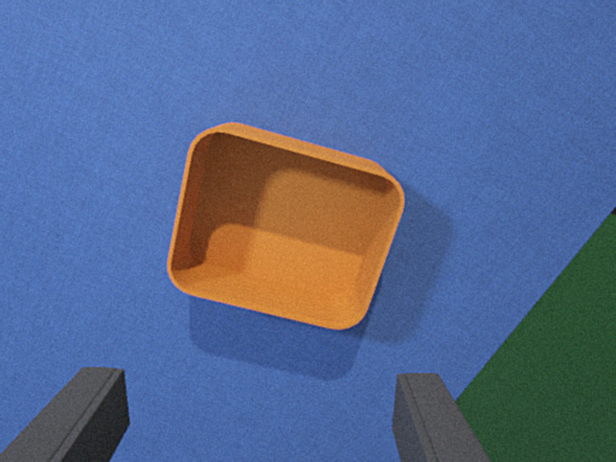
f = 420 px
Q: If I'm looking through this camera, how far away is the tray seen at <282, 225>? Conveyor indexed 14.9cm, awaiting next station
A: 26.8cm
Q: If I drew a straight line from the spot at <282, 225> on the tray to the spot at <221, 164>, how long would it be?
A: 5.3cm
